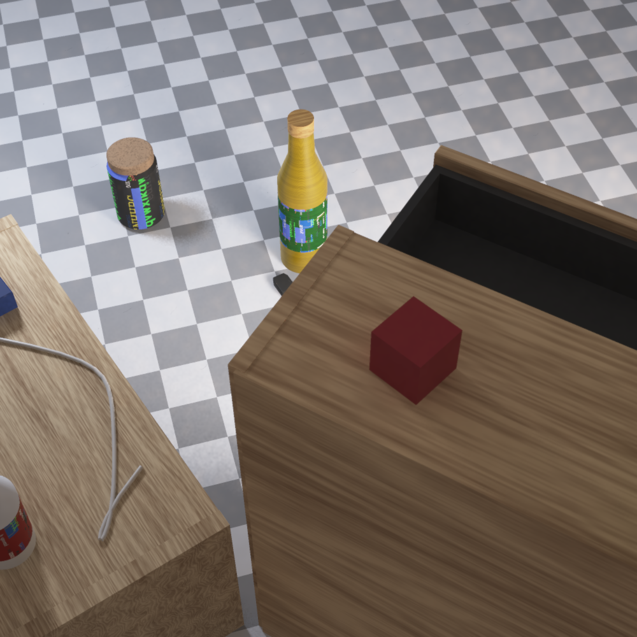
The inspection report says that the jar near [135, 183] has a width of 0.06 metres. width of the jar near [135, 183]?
0.06 metres

